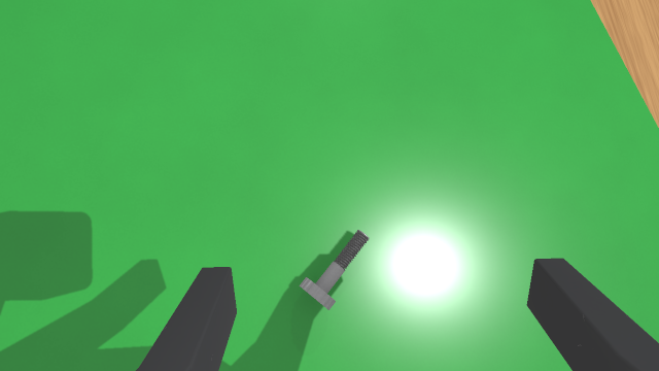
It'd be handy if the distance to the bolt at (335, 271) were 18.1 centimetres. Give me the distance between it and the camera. 16 centimetres
